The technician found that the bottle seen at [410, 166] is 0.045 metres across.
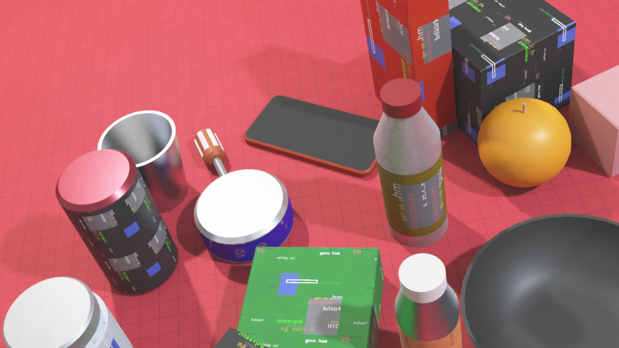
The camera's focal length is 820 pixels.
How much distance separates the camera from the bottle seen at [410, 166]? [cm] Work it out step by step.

True span = 4.5 cm (given)
Opposite edges: (378, 166), (442, 159)
Apparent span = √((442 - 378)² + (166 - 159)²) = 64 px
Depth = focal length · true span / apparent span = 820 · 4.5 / 64 = 57.7 cm
